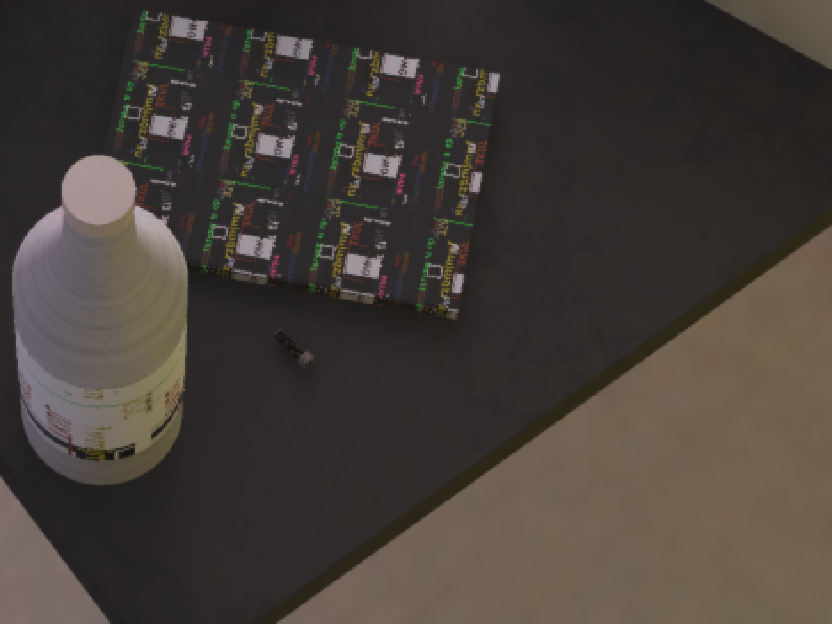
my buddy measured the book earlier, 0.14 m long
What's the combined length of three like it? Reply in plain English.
Going by the figure you gave, it's 0.42 m.
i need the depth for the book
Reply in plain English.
That's 1.67 m.
